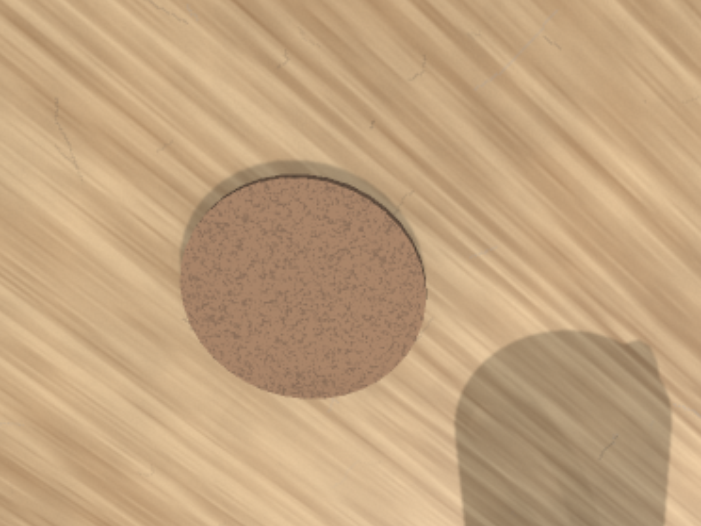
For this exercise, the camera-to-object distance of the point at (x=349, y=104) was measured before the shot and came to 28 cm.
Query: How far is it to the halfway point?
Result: 14 cm
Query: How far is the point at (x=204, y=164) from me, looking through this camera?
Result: Around 29.2 cm
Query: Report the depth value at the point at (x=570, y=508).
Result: Around 32.3 cm
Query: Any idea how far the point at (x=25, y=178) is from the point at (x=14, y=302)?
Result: Around 3.9 cm
